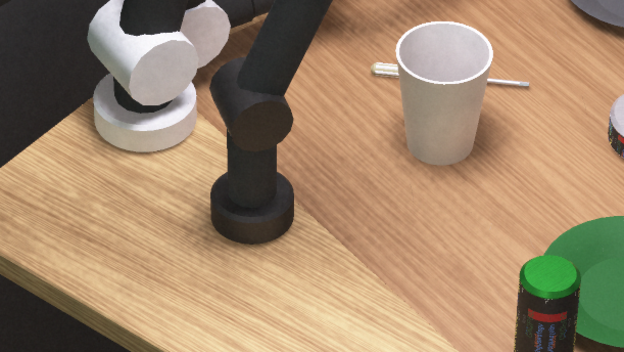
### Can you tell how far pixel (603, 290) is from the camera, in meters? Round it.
Approximately 2.7 metres.

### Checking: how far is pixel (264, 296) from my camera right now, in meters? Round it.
2.7 metres from the camera.

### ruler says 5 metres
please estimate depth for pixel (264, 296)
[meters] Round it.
That's given as 5 metres.

